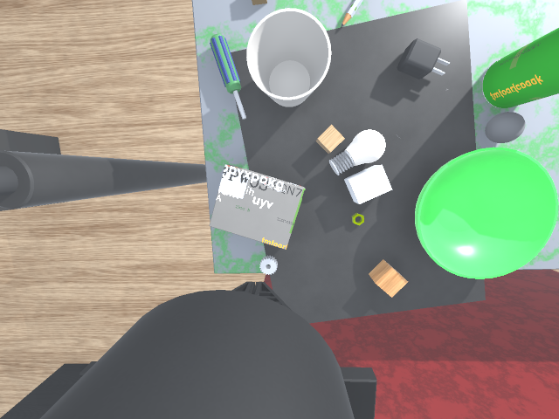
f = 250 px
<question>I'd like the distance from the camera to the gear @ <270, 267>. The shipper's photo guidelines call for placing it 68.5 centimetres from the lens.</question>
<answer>About 38.6 centimetres.</answer>
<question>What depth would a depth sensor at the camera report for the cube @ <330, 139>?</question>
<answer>About 33.6 centimetres.</answer>
